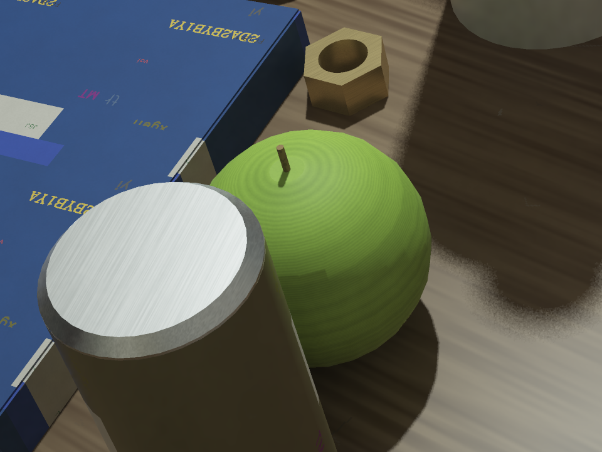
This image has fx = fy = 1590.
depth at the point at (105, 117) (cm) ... 64
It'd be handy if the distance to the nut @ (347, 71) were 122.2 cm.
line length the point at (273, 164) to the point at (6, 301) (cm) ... 12.2
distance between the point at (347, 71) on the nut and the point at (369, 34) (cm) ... 2.3
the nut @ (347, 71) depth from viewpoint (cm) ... 64.2
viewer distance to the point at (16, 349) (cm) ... 56.1
